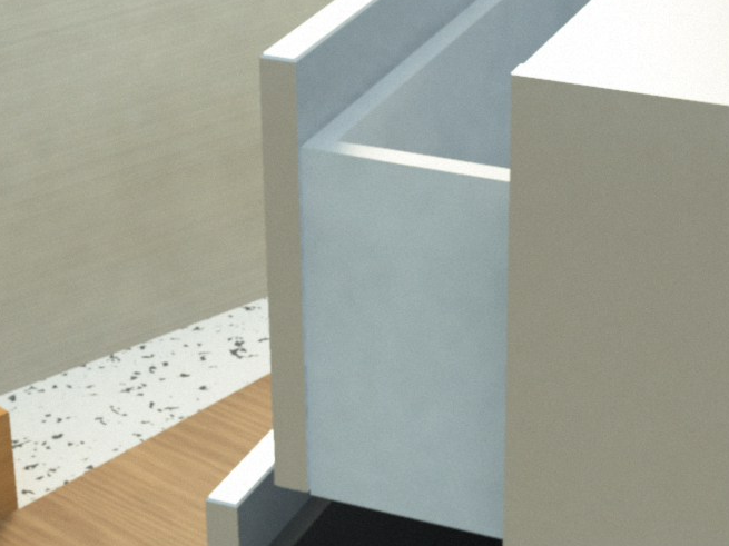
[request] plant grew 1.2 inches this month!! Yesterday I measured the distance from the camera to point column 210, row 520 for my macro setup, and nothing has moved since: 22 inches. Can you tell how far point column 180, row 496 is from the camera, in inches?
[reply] 30.9
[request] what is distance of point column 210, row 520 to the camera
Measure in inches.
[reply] 22
